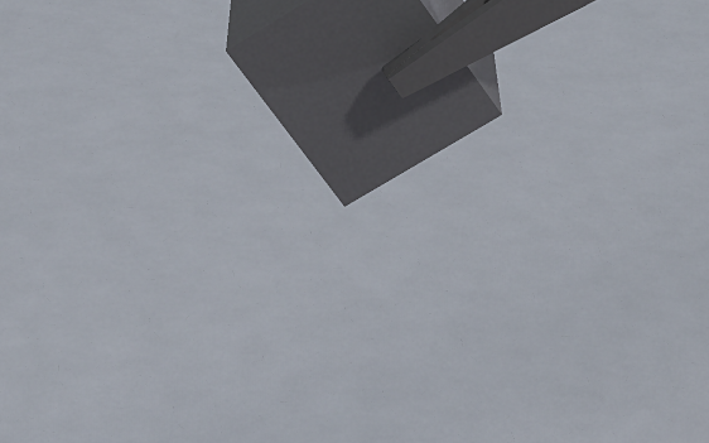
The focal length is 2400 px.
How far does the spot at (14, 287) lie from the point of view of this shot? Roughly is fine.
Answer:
Looks like 301 cm.
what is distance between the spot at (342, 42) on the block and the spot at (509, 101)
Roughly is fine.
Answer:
Roughly 332 cm in a straight line.
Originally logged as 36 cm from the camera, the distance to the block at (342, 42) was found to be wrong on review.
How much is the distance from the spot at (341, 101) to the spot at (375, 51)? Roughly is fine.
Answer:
I get 1 cm.
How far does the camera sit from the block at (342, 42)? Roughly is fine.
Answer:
Close to 37 cm.
